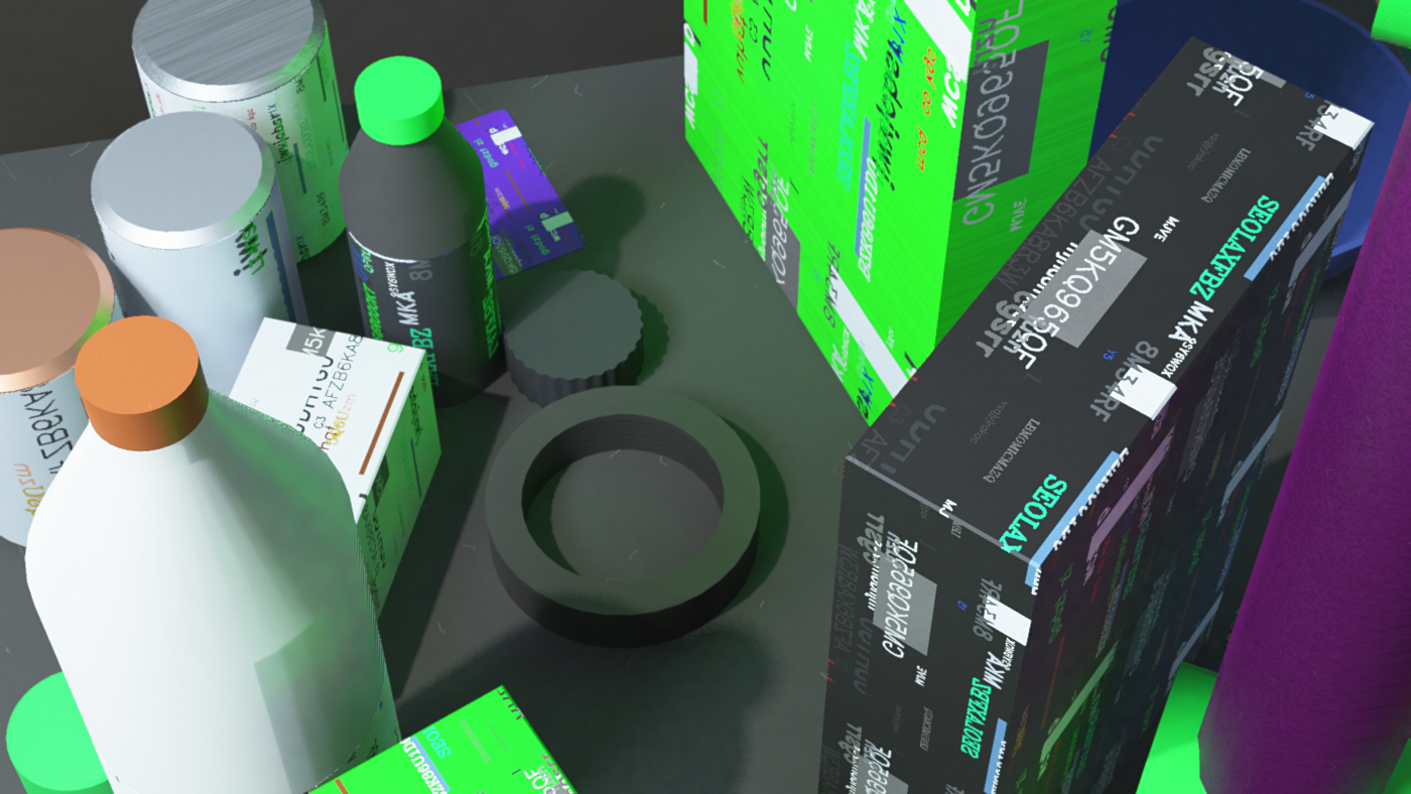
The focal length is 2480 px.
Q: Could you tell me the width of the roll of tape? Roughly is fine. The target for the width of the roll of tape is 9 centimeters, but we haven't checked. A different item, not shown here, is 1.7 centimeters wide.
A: 10 centimeters.
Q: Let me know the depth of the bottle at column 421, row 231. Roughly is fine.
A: 89 centimeters.
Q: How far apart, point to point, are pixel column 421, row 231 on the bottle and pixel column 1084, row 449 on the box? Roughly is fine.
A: 34 centimeters.
